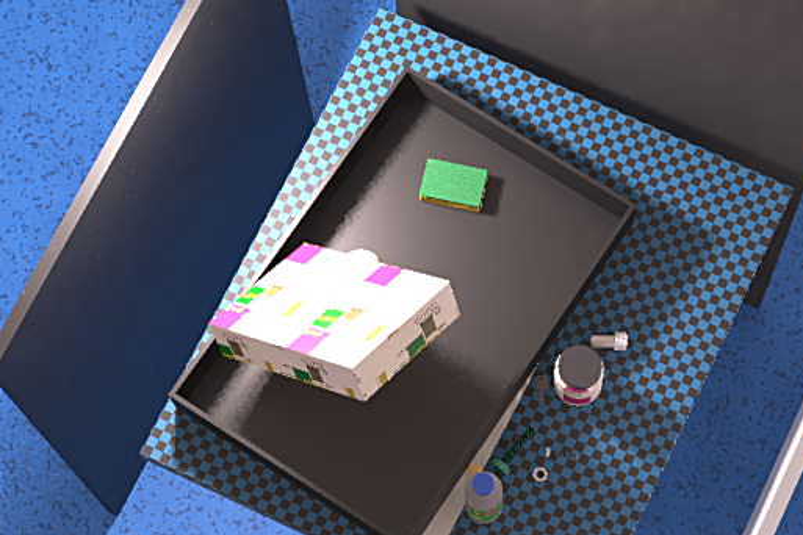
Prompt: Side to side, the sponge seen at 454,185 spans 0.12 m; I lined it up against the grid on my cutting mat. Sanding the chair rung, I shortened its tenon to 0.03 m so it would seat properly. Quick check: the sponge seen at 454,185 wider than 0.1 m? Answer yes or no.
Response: Yes.

